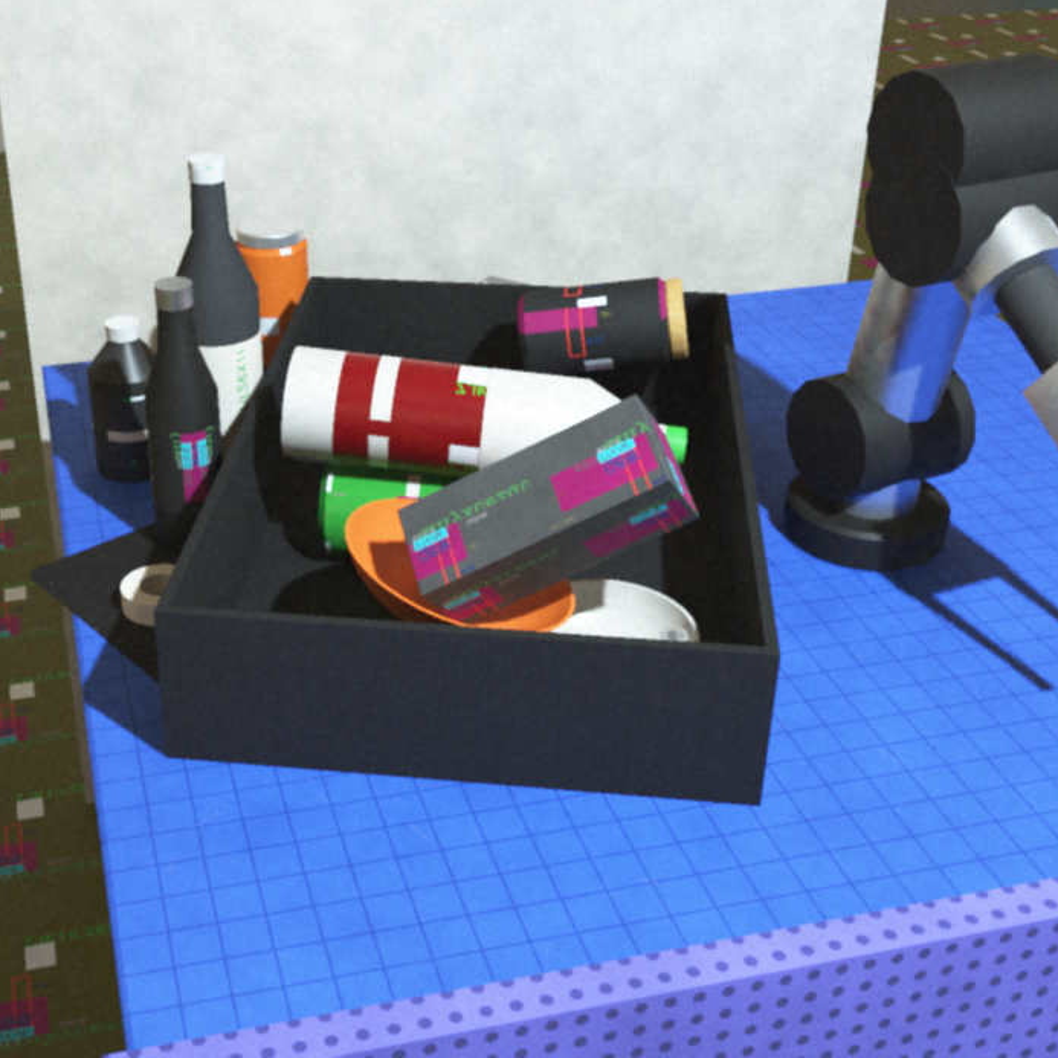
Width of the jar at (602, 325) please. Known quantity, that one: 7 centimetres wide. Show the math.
Actual size = 7.0 cm (from the question)
So the width is 7.0 cm.
